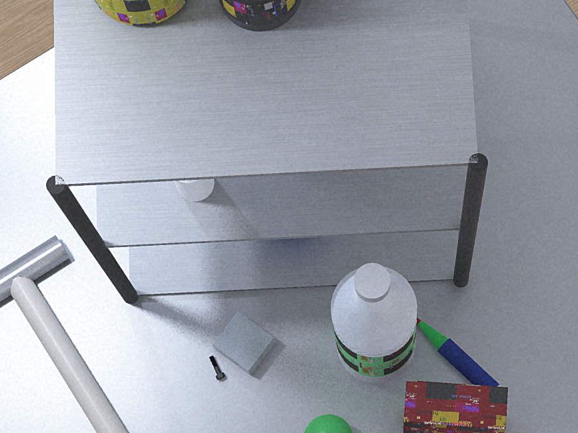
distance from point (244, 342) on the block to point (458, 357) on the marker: 0.21 m
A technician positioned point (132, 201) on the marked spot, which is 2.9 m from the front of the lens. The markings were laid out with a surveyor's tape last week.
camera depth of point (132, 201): 2.9 m
